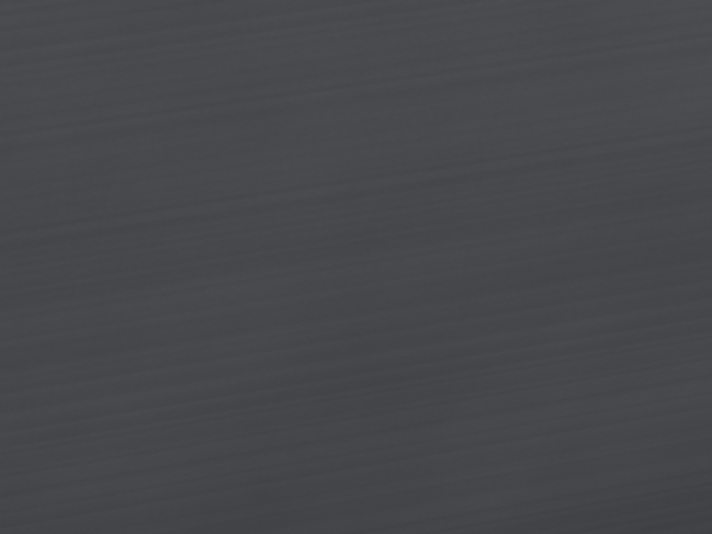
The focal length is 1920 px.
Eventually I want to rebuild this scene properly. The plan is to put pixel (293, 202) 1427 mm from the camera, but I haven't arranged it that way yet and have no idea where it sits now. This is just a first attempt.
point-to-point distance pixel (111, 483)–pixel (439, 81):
107 mm
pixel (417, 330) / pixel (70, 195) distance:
76 mm
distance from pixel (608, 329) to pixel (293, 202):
76 mm
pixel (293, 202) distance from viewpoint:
347 mm
